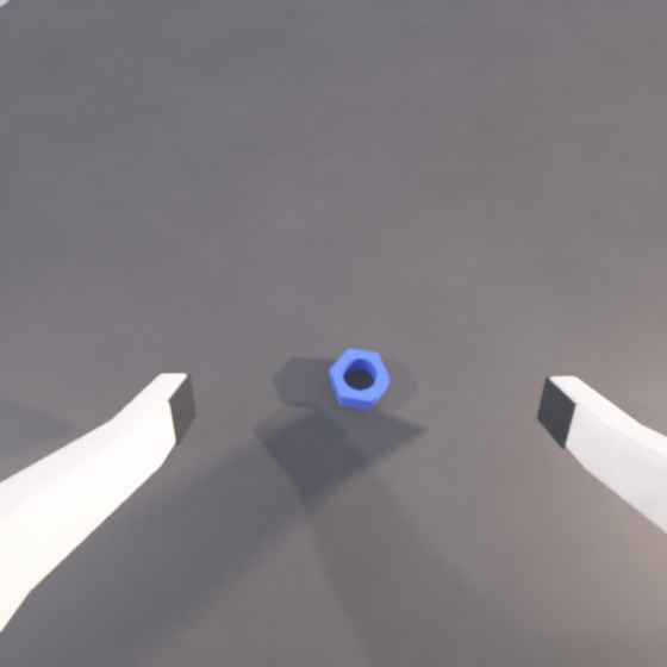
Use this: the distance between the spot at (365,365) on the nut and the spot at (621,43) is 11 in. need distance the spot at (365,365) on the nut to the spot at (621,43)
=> 11 in
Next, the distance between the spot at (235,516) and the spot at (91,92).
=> 9.7 in
